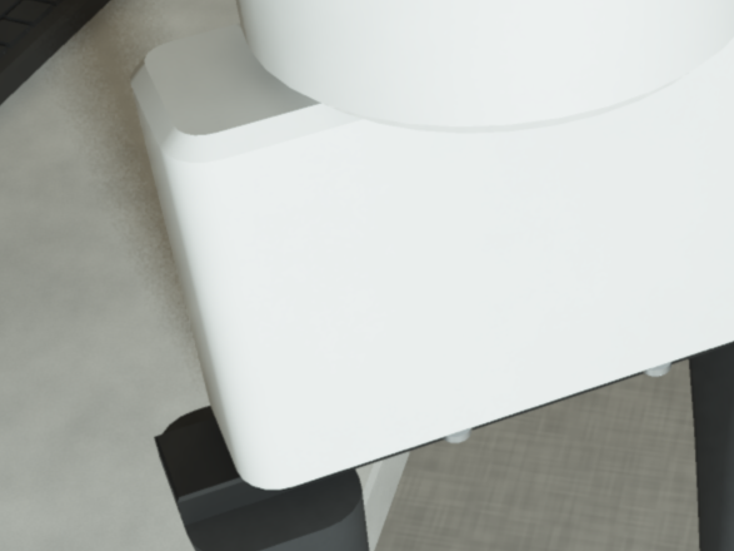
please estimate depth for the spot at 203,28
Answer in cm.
83.4 centimeters, roughly.
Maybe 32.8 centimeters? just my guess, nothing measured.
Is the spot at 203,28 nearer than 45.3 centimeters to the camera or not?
no
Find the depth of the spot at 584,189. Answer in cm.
Close to 23.6 centimeters.
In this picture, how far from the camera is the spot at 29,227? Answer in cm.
73 centimeters.
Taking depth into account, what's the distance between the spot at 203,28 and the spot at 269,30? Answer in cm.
Estimated: 63.1 centimeters.
